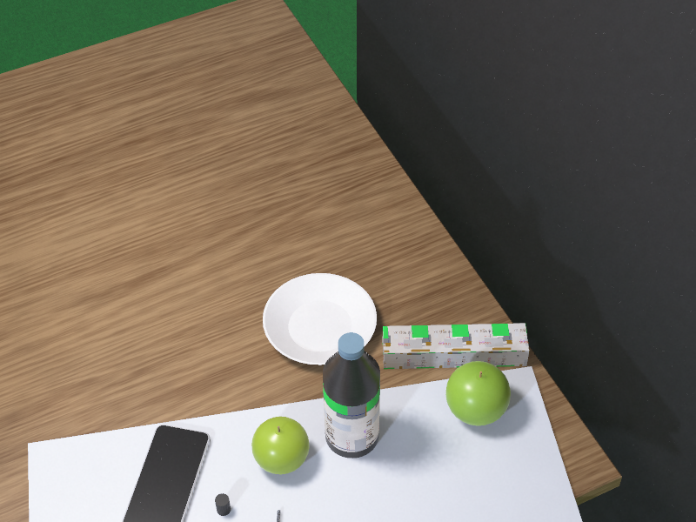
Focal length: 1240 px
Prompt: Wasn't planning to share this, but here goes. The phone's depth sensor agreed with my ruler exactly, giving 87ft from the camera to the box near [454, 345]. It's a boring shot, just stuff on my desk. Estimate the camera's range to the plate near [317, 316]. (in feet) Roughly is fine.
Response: 6ft.

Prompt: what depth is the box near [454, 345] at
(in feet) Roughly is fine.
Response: It looks closer to 5ft, so I'd double-check that 87ft.

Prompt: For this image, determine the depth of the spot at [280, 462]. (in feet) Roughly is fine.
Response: 5ft.

